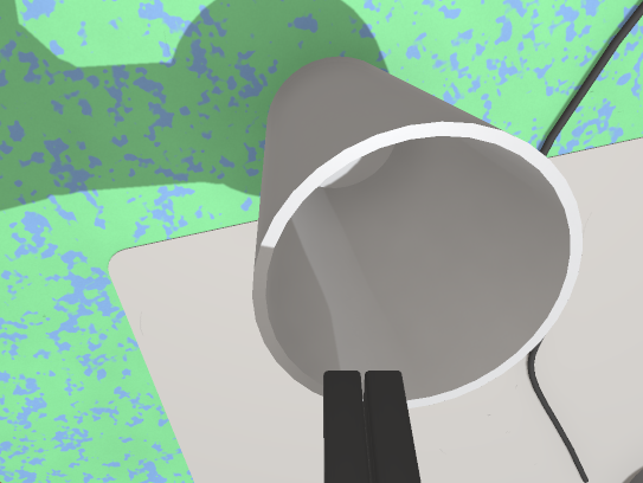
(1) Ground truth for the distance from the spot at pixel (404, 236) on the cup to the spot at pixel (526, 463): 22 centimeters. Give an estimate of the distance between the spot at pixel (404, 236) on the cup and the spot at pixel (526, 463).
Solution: 22 centimeters
